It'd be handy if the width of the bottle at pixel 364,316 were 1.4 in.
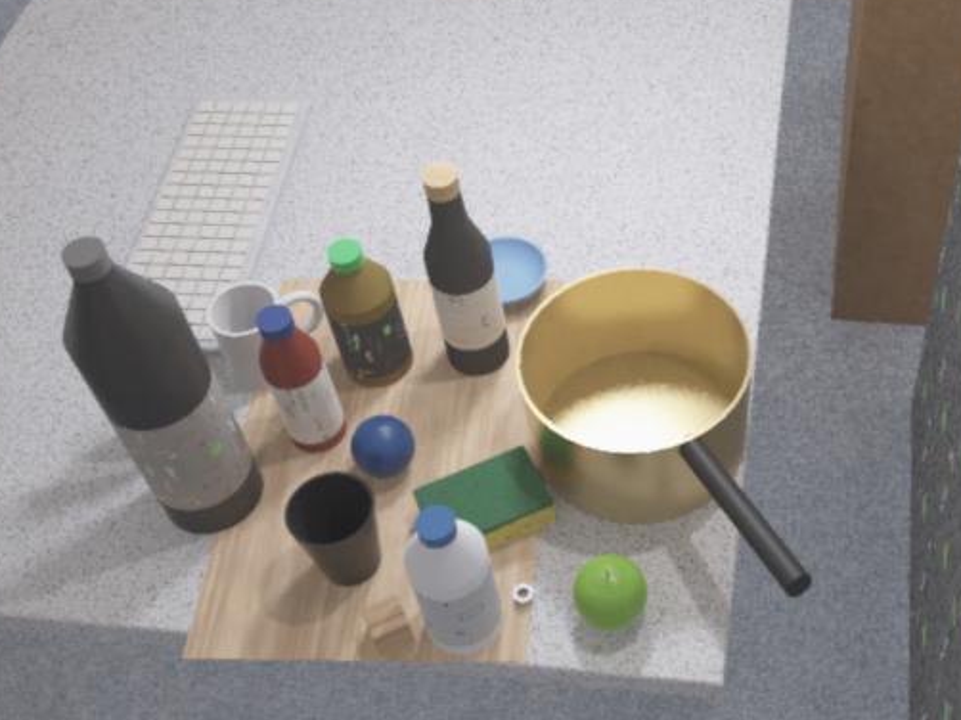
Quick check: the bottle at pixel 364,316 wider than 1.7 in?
yes
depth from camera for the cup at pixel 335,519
about 44.9 in
